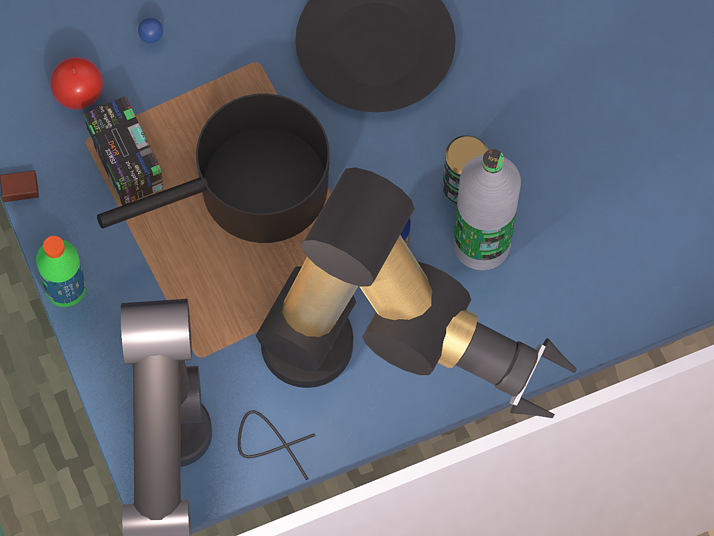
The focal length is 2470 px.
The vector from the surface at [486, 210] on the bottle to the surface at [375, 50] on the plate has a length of 0.46 m.
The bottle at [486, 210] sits 3.54 m from the camera.
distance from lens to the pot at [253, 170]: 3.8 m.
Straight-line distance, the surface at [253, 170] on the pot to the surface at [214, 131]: 0.09 m.
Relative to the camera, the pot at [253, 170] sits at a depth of 3.8 m.
